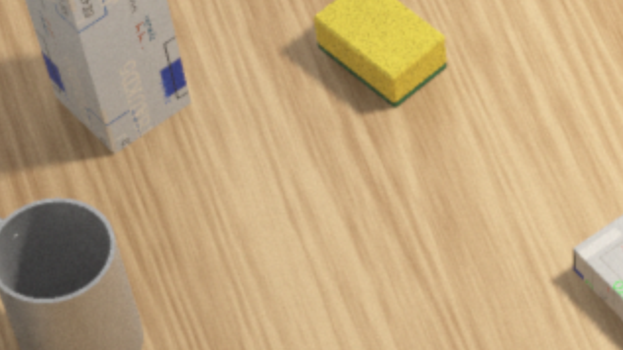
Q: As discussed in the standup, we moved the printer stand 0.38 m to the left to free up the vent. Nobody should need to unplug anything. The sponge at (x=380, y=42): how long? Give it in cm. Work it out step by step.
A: Distance from the camera ≈ 174.0 cm
Edge pixels: (332, 4), (430, 80)
Span in pixels = sqrt((430 - 332)^2 + (80 - 4)^2) = 124 px
Focal length ≈ 2330 px
Actual span = distance from the camera * span in pixels / focal length = 174.0 * 124 / 2330 = 9.3 cm
